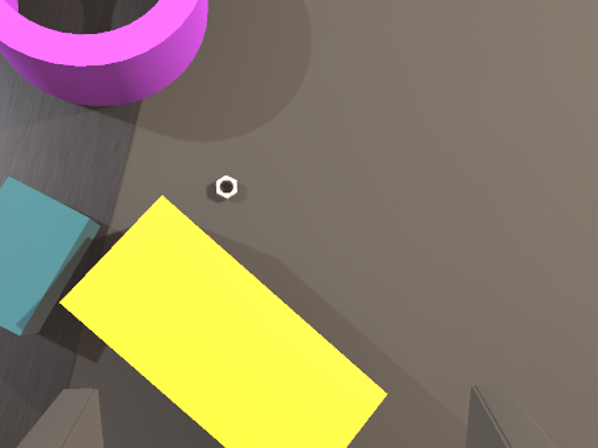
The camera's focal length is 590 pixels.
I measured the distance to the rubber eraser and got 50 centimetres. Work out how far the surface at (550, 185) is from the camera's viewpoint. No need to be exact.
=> 31 centimetres.
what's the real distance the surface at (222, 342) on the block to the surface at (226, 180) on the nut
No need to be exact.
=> 9 centimetres.
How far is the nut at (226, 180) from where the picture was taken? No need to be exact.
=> 28 centimetres.
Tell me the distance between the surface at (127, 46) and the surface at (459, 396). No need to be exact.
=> 22 centimetres.
